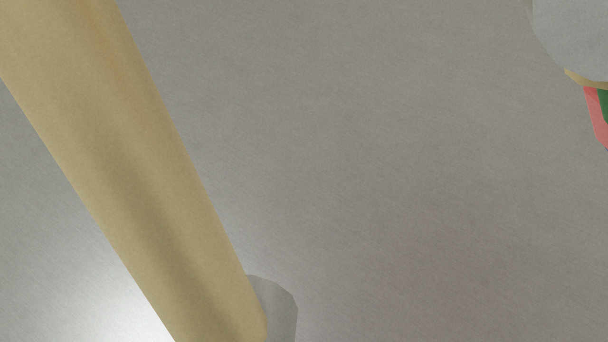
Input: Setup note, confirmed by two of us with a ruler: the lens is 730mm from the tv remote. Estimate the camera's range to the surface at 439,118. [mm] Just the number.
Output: 1047
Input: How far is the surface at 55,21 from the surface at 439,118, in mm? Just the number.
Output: 781
